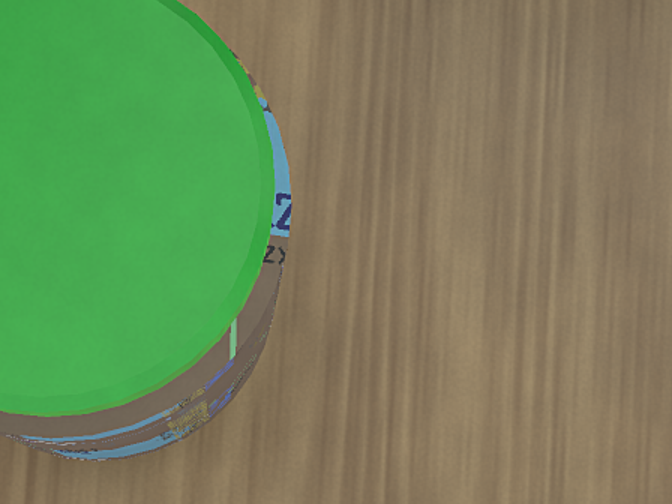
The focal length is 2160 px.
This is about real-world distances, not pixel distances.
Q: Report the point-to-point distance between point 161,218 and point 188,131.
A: That's roughly 0.5 inches.
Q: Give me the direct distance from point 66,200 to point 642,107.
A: I'd say 6.8 inches.
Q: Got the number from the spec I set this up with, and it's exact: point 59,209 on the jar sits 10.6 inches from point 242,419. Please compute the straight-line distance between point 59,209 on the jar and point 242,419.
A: It comes to 10.6 inches.
